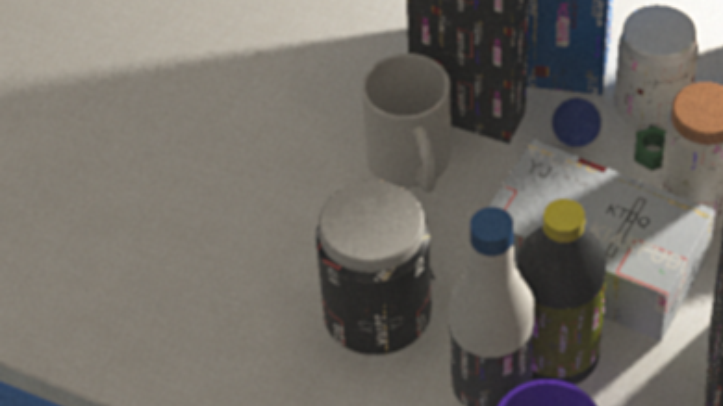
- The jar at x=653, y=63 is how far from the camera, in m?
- 1.65 m
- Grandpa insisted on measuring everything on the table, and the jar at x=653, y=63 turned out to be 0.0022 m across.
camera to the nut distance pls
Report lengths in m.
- 1.7 m
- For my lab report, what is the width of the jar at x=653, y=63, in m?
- I think there's been a mix-up: it looks like 0.07 m, not 0.0022 m.
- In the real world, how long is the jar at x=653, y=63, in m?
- 0.11 m
